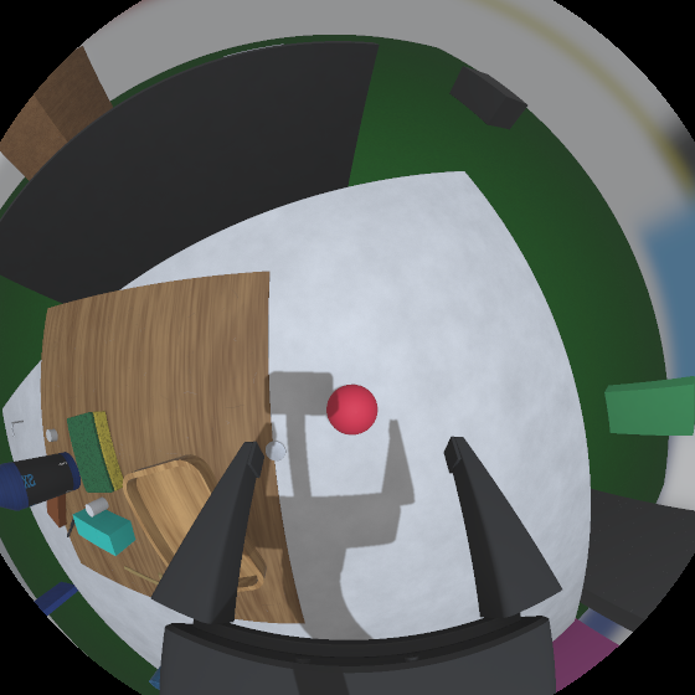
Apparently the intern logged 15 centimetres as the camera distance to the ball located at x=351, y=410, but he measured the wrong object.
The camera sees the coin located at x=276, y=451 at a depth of 20.9 centimetres.
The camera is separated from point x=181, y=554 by 6.1 centimetres.
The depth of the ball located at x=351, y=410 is 18.4 centimetres.
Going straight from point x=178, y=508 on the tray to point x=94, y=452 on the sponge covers 11.2 centimetres.
